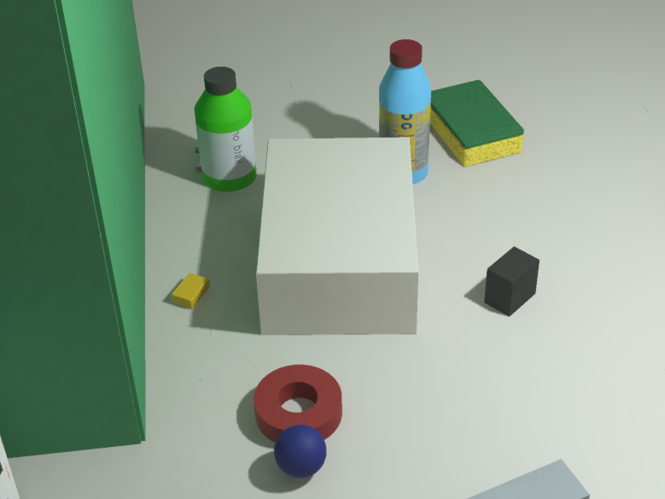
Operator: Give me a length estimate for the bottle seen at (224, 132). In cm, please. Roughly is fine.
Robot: About 13cm, I think.
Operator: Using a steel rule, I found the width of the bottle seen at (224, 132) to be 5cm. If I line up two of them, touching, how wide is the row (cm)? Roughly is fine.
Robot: That comes to 10cm.
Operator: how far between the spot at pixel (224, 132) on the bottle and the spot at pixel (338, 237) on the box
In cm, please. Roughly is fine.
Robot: 17cm
